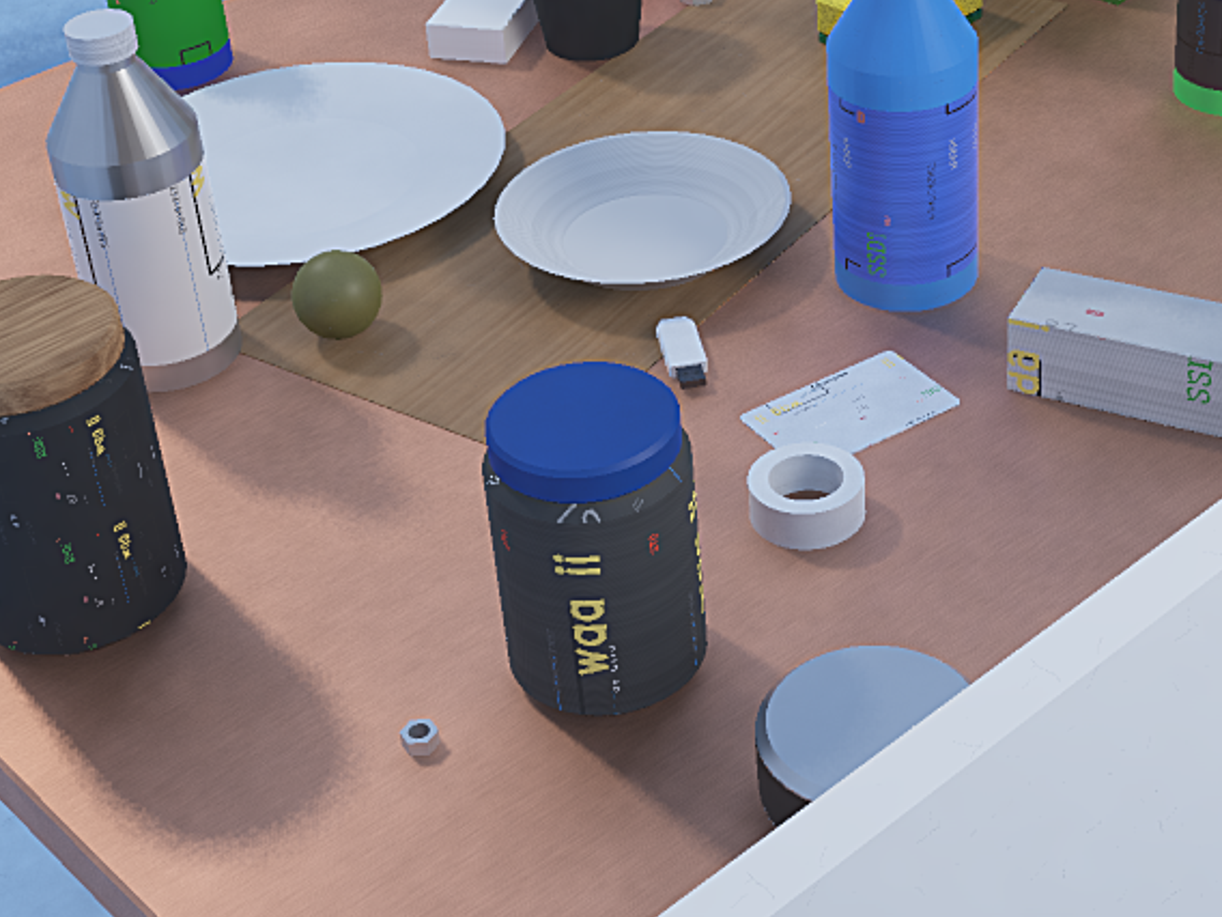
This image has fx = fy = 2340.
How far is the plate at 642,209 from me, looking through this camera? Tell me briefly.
The scene depth at the plate at 642,209 is 120.4cm.
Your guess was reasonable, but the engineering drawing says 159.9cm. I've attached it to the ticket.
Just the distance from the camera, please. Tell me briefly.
The scene depth at the plate at 642,209 is 159.9cm.
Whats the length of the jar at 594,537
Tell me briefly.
The longest visible dimension of the jar at 594,537 is 17.7cm.
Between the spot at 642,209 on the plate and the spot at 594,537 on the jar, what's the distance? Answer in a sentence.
Taking depth into account, the spot at 642,209 on the plate and the spot at 594,537 on the jar are 51.3cm apart.
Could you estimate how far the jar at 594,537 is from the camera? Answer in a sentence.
Seen from the camera, the jar at 594,537 lies at a depth of 111.6cm.
